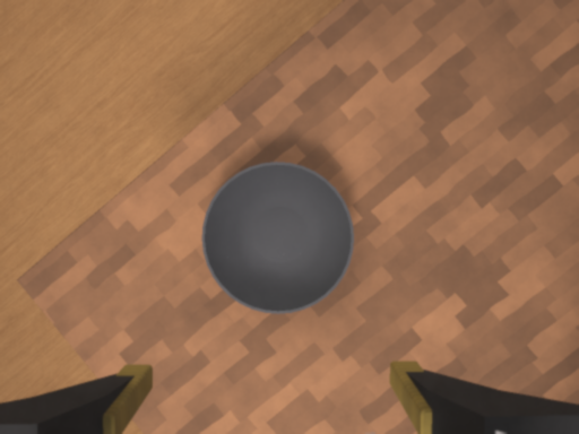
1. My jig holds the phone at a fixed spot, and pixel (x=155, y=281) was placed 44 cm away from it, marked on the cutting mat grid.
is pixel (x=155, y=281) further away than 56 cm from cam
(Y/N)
N.
